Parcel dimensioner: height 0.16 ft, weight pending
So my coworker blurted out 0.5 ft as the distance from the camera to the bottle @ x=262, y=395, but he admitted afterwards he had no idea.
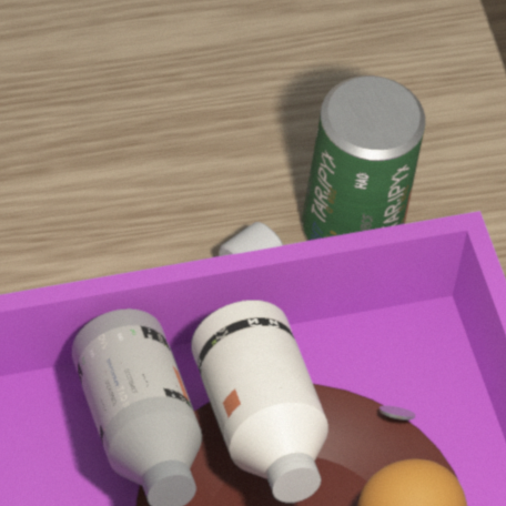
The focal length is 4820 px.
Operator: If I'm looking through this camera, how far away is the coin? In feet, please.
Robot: Looks like 9.8 ft.
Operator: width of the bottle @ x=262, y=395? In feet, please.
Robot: 0.2 ft or so.
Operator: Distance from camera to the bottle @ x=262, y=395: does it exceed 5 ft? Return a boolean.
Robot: True
